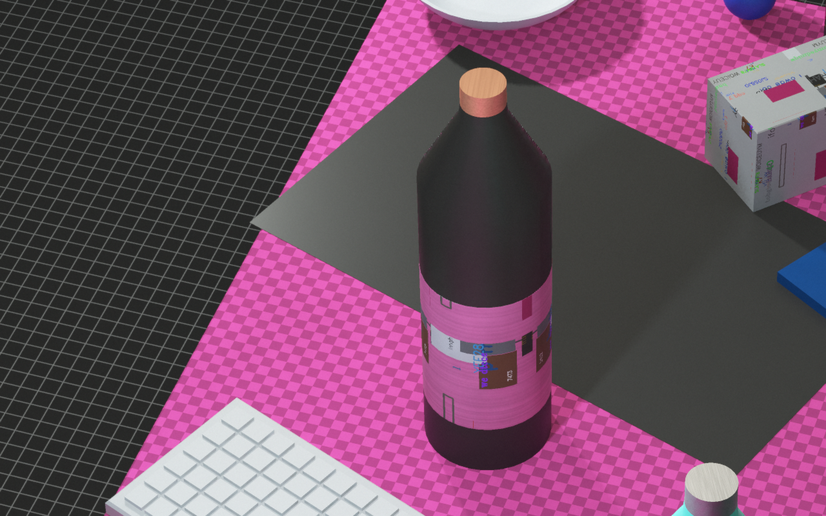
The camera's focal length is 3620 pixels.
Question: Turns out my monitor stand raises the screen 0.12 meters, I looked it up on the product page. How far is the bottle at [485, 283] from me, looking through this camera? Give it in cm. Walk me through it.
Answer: Physical span ≈ 8.7 cm
Edges: (419, 268), (551, 268)
Span in the image = 551 - 419 = 132 px
Distance = focal length · physical span / span in the image = 3620 · 8.7 / 132 = 238.6 cm
